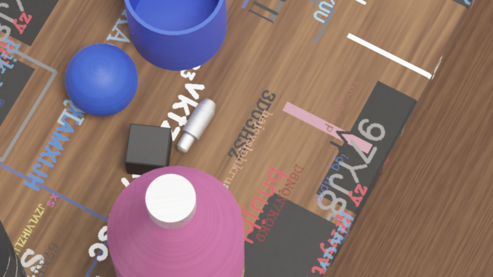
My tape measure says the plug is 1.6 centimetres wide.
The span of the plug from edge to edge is 1.6 centimetres.
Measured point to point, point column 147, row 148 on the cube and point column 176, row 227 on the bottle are 33.5 centimetres apart.
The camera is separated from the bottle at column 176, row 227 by 126.8 centimetres.
